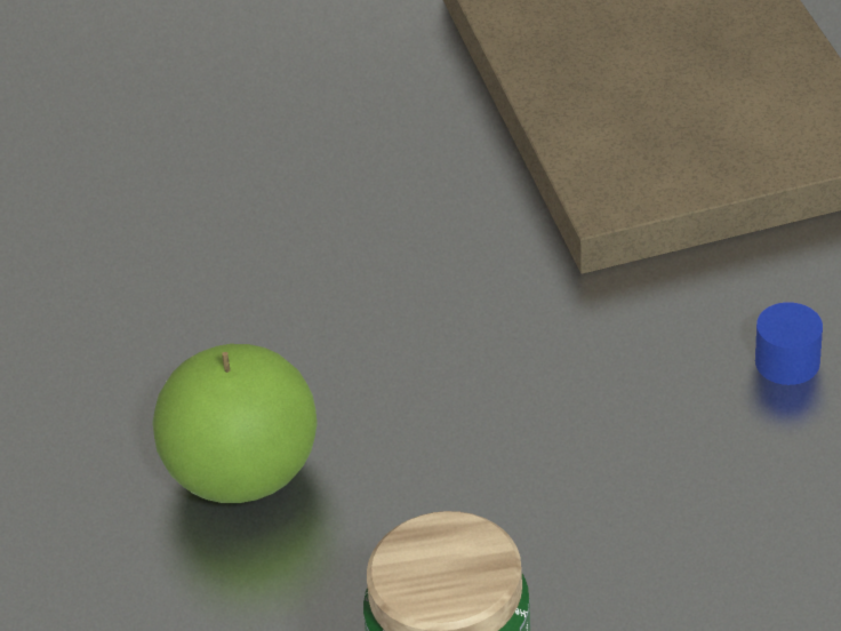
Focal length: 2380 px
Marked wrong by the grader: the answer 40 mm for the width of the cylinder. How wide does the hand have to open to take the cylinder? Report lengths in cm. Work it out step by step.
Depth: about 112.3 cm
Edge pixels: (757, 341), (820, 345)
Size in the image = sqrt((820 - 757)^2 + (345 - 341)^2) = 63 px
Physical size = depth * size in the image / focal length = 112.3 * 63 / 2380 = 3.0 cm
